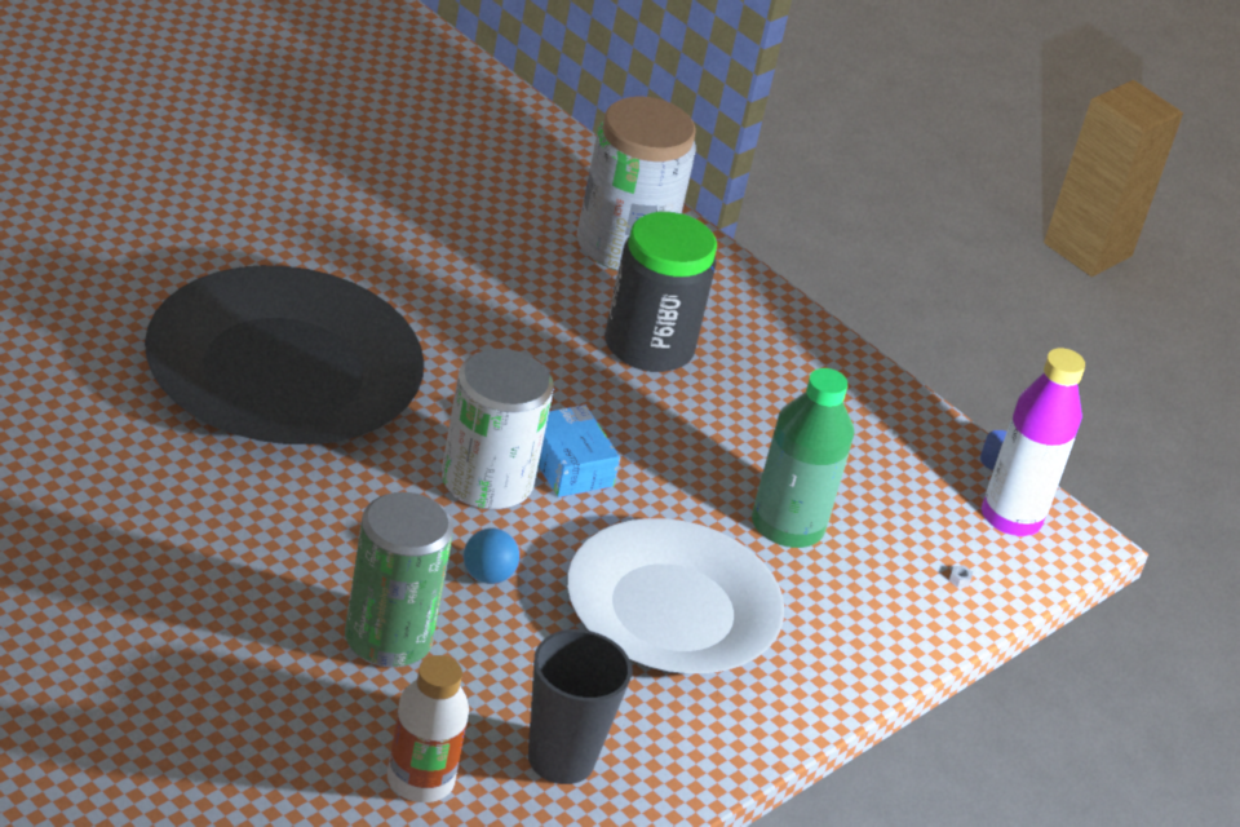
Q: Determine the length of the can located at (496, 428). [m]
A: Roughly 0.13 m
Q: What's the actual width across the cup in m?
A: Roughly 0.06 m
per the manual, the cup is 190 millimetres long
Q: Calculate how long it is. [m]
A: 0.19 m
